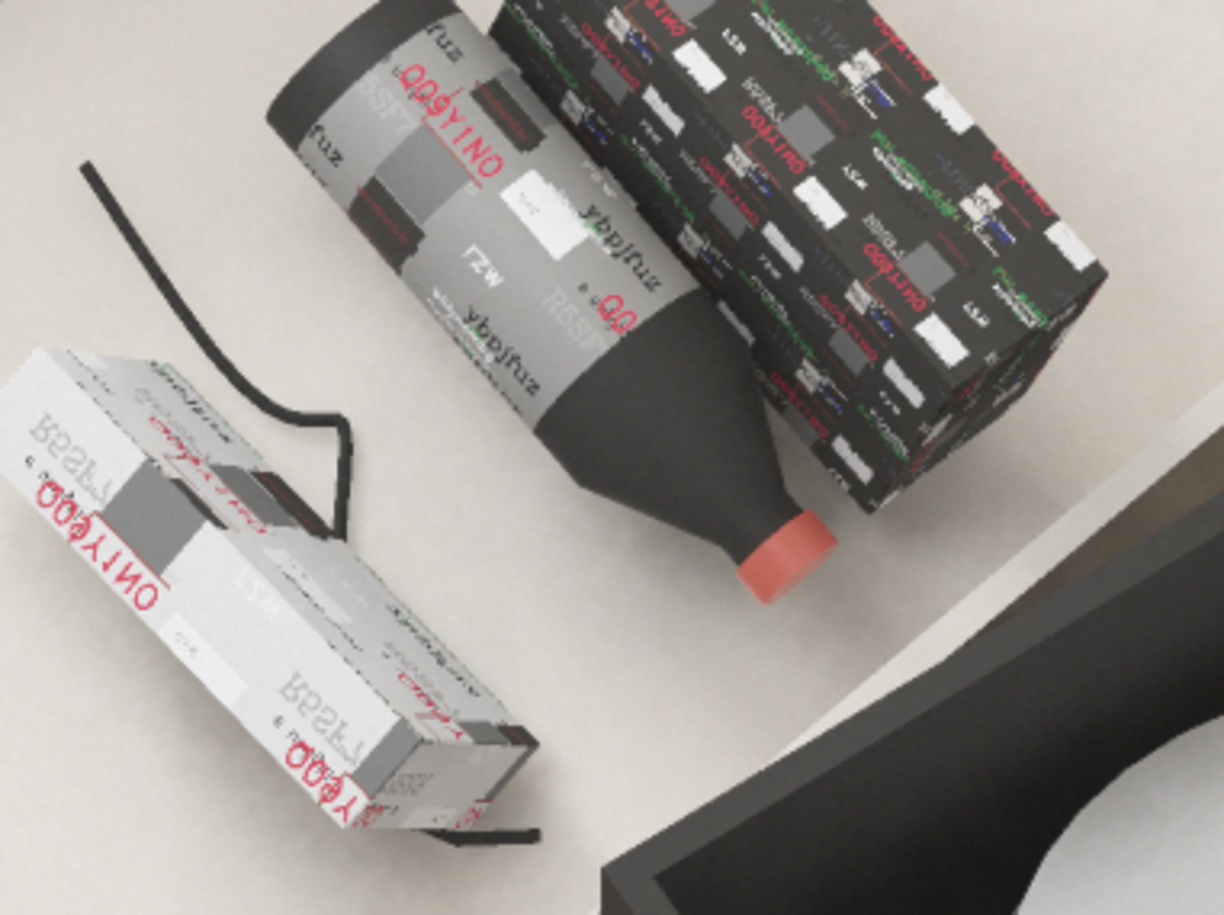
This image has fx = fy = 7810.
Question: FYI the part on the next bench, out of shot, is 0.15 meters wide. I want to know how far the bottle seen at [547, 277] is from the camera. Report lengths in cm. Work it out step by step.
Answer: Physical span ≈ 6.7 cm
Endpoints: (486, 378), (654, 234)
Apparent span = √((654 - 486)² + (378 - 234)²) = 221 px
Distance from the camera = focal length × physical span / apparent span = 7810 × 6.7 / 221 = 236.8 cm
